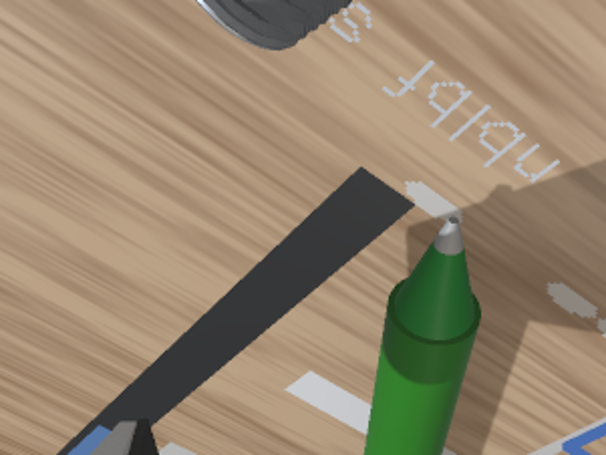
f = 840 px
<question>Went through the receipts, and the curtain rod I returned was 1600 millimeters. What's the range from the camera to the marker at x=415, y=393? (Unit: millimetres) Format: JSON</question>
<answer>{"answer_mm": 144}</answer>
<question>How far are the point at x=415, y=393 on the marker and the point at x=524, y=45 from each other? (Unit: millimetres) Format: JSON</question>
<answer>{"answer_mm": 63}</answer>
